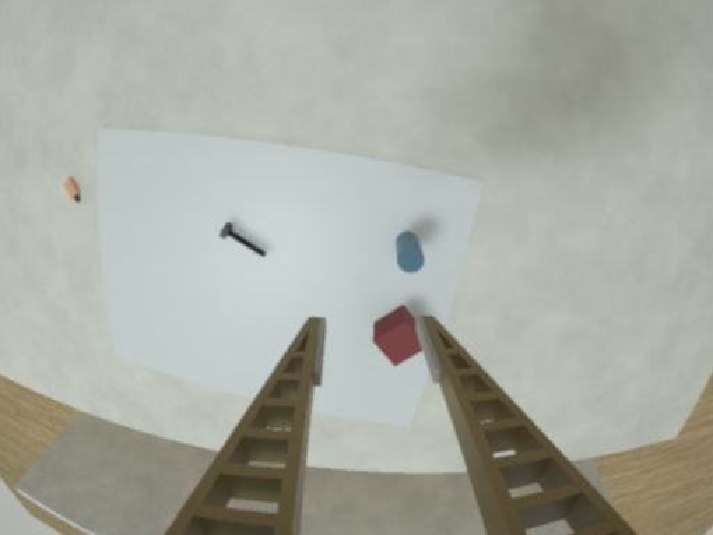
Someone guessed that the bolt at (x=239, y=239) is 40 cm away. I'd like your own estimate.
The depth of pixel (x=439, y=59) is 23.6 cm.
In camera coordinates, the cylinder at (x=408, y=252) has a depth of 24.8 cm.
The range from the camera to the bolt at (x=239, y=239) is 28.6 cm.
